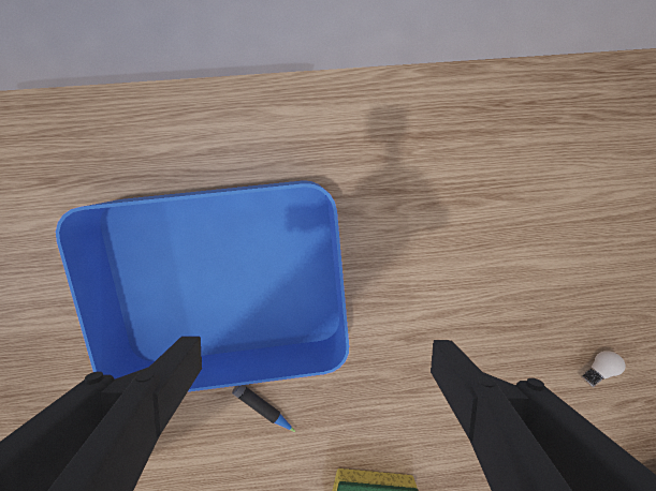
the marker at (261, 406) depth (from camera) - 391 mm
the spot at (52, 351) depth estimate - 369 mm
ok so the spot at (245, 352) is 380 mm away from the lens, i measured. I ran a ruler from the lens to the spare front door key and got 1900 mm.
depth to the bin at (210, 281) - 362 mm
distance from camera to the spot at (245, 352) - 380 mm
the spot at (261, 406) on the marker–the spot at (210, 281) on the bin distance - 158 mm
